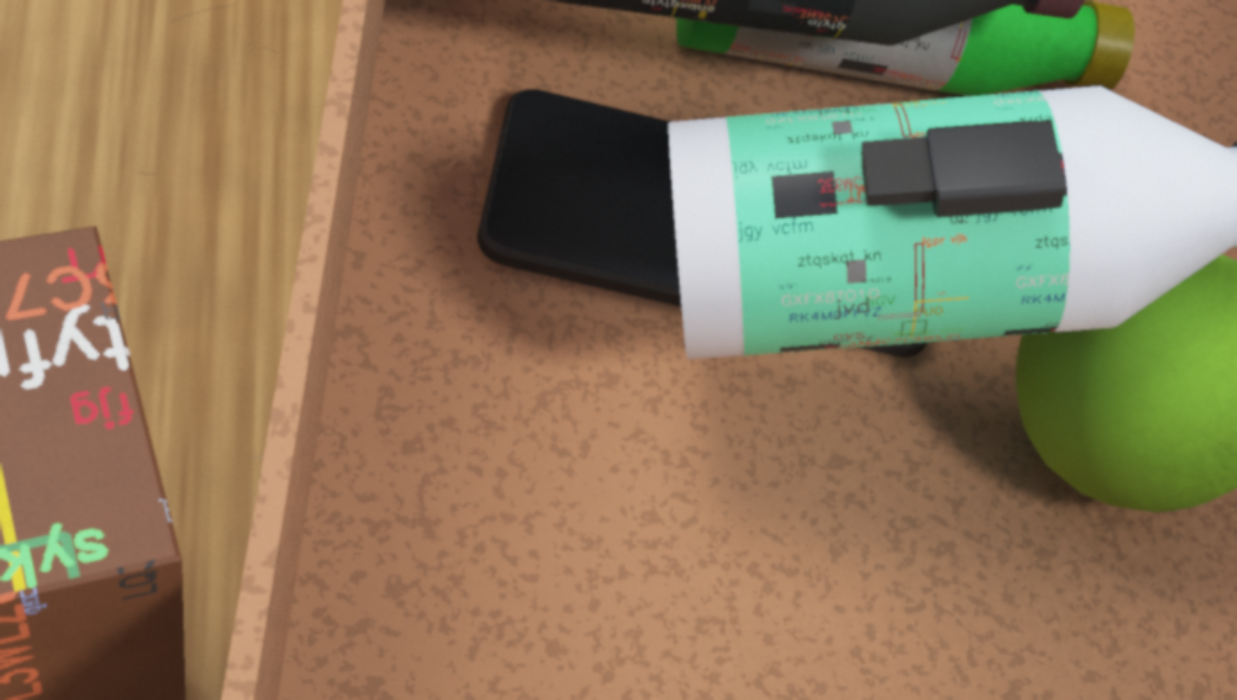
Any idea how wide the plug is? 23 millimetres
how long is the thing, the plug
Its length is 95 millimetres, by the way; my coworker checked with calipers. 95 millimetres
